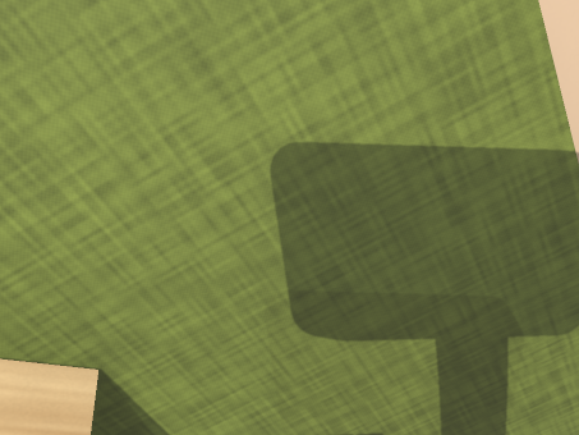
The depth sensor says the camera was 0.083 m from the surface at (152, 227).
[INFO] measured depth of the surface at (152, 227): 0.083 m
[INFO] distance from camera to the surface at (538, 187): 0.091 m
